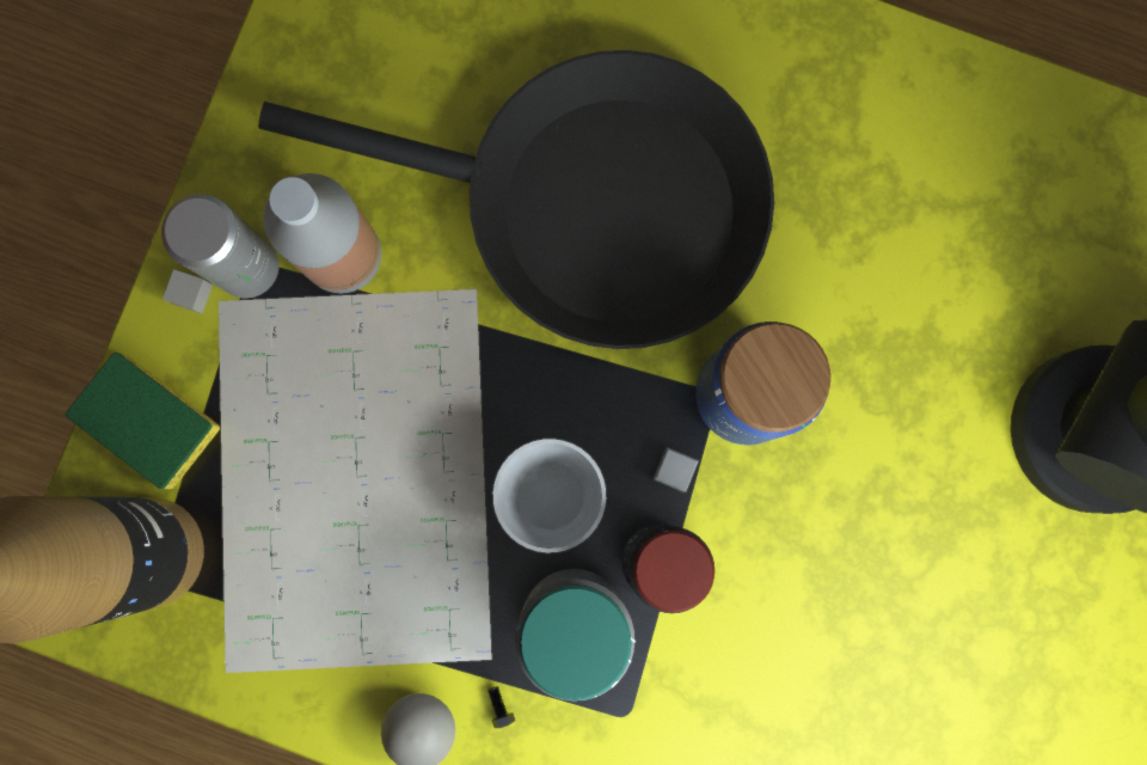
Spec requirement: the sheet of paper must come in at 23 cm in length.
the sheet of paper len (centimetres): 29.6
